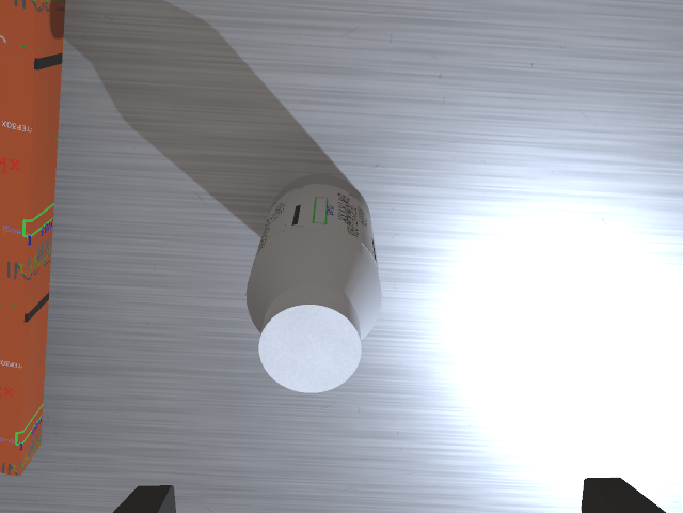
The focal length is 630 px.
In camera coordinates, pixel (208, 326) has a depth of 0.301 m.
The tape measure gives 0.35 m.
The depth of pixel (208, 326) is 0.35 m.
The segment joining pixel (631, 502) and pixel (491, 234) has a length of 0.194 m.
